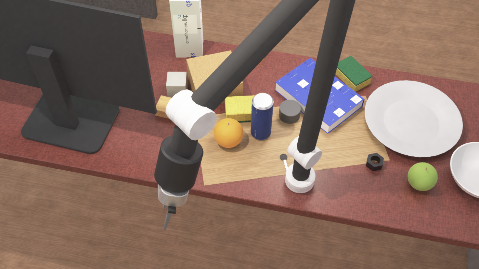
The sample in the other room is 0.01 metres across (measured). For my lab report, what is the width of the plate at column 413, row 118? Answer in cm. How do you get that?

Distance from the camera ≈ 152.0 cm
Edges: (365, 106), (462, 130)
Size in the image = √((462 − 365)² + (130 − 106)²) = 100 px
Focal length ≈ 580 px
Actual size = distance from the camera × size in the image / focal length = 152.0 × 100 / 580 = 26.2 cm
